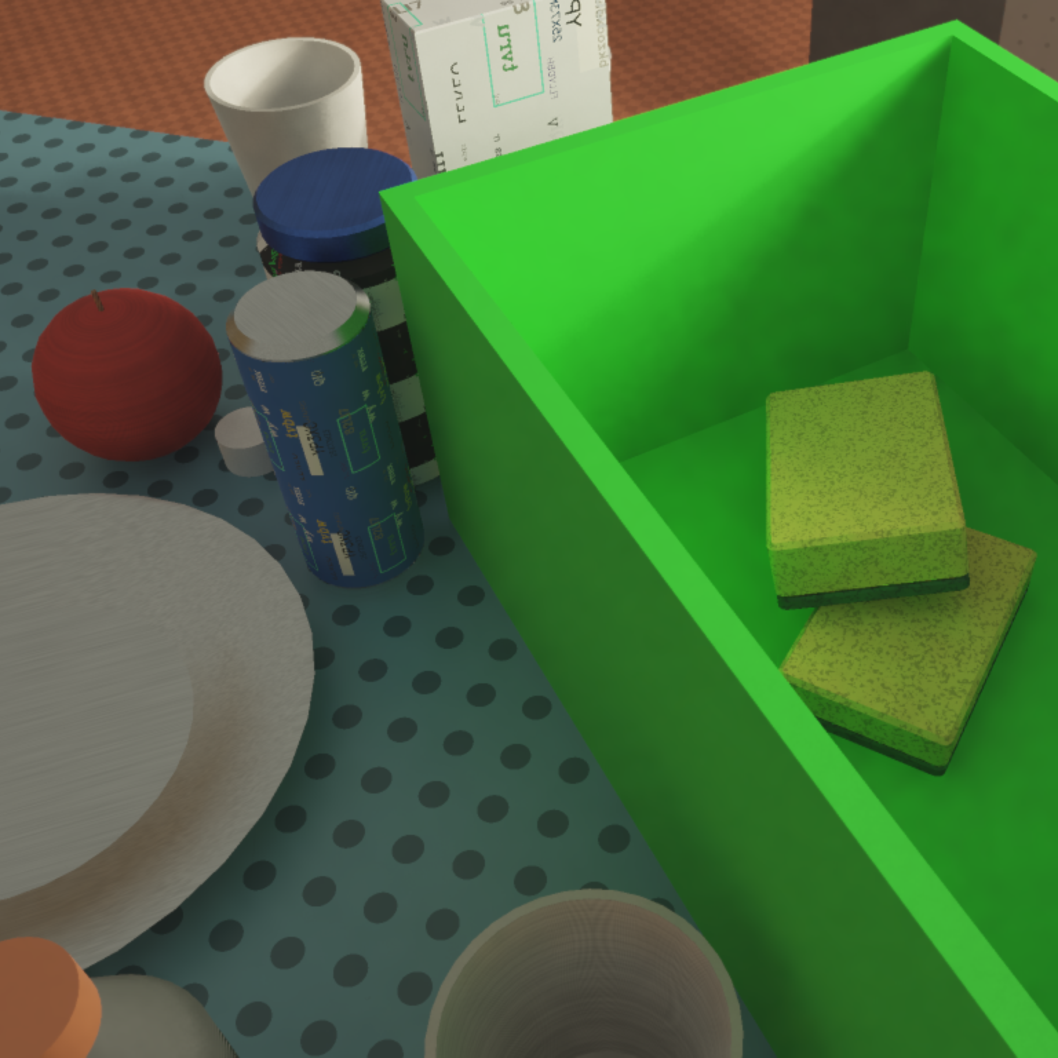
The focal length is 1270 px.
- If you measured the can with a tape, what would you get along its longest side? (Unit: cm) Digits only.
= 13.7
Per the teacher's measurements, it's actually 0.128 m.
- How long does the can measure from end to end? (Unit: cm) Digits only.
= 12.8
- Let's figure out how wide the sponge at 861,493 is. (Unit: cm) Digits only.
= 6.9
